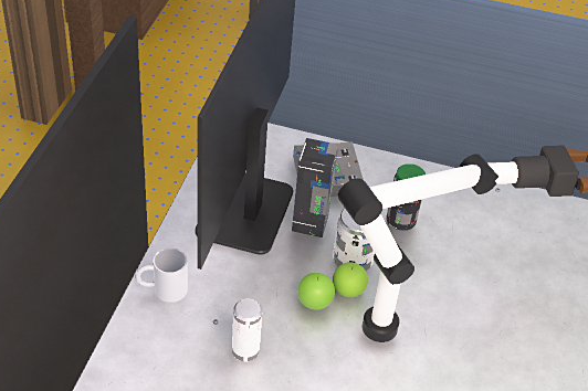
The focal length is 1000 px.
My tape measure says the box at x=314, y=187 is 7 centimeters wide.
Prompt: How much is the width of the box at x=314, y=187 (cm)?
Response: 7 centimeters

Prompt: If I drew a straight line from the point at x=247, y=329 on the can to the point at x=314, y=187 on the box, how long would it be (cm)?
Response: About 35 centimeters

